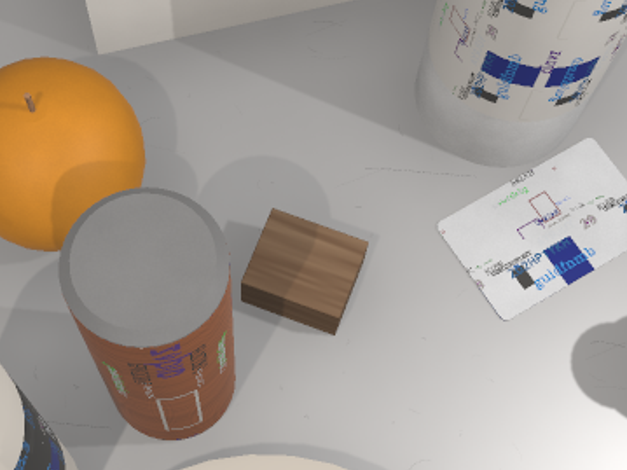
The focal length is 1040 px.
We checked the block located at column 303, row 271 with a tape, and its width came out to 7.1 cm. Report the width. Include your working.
True span = 7.1 cm (from the question)
So the width is 7.1 cm.
